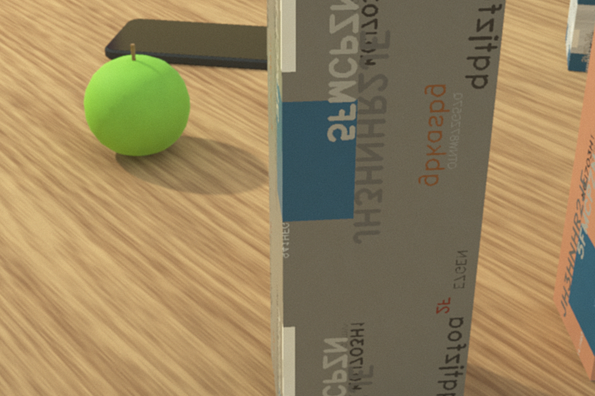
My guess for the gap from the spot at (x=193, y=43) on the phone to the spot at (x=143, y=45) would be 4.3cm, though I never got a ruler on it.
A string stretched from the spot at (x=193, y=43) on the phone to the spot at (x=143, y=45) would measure 3.7cm.
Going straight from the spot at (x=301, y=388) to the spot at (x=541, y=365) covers 12.8cm.
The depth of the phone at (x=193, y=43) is 78.2cm.
